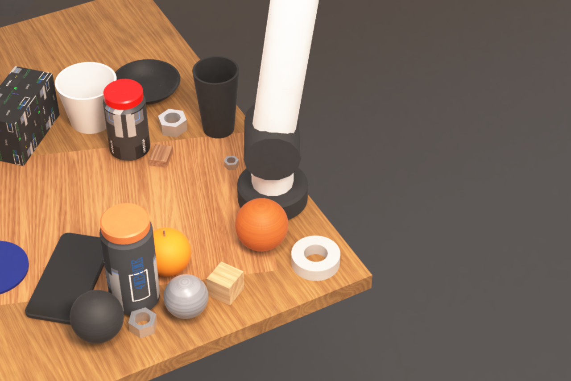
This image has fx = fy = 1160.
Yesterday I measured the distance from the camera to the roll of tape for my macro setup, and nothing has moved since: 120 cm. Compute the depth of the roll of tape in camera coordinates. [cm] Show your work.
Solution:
Distance from the camera = 120.0 cm (your figure)
So the depth is 120.0 cm.
